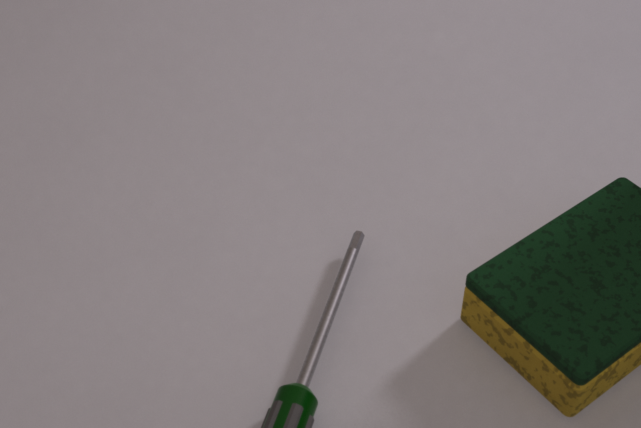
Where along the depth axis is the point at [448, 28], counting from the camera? about 47.9 cm
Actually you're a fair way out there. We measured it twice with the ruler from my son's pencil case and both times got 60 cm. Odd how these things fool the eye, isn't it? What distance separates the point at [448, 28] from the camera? 60 cm
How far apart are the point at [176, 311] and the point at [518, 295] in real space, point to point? about 16.6 cm
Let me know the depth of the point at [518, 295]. about 39.5 cm
